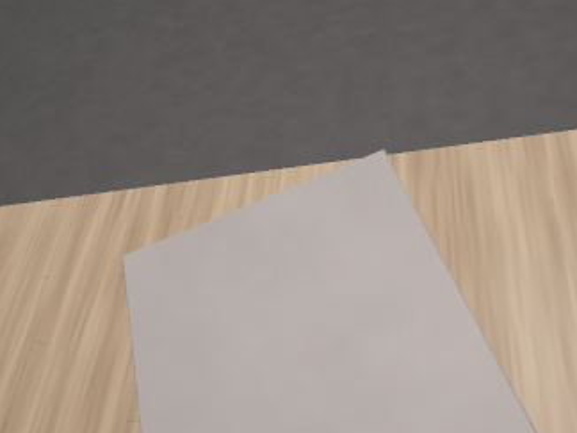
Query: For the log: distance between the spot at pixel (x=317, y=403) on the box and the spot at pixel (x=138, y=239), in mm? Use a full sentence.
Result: In the real scene, the spot at pixel (x=317, y=403) on the box and the spot at pixel (x=138, y=239) are separated by 219 mm, point to point.
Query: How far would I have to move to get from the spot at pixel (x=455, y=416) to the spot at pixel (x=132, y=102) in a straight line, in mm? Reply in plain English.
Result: Straight-line distance, the spot at pixel (x=455, y=416) to the spot at pixel (x=132, y=102): 2034 mm.
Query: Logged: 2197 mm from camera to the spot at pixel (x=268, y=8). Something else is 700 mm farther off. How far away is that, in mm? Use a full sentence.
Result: It works out to 2897 mm.
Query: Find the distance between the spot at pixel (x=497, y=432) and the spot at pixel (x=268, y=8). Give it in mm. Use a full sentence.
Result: Measured point to point, the spot at pixel (x=497, y=432) and the spot at pixel (x=268, y=8) are 2172 mm apart.
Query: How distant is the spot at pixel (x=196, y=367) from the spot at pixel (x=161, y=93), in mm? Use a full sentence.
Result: From the spot at pixel (x=161, y=93) to the spot at pixel (x=196, y=367) it is 1949 mm.
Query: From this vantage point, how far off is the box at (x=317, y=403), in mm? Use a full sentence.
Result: In camera coordinates, the box at (x=317, y=403) has a depth of 190 mm.
